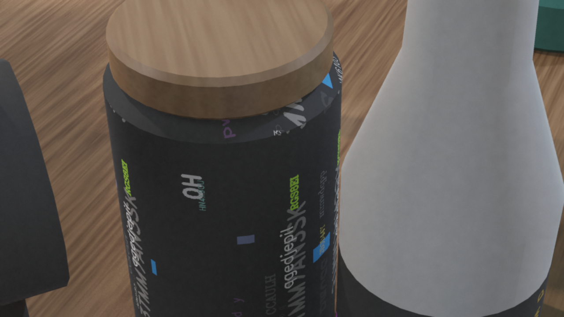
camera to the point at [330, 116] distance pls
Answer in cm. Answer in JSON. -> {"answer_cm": 31.4}
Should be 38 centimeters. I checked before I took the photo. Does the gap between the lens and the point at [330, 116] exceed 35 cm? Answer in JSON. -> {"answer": true}
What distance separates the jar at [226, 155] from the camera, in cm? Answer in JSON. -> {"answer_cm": 36}
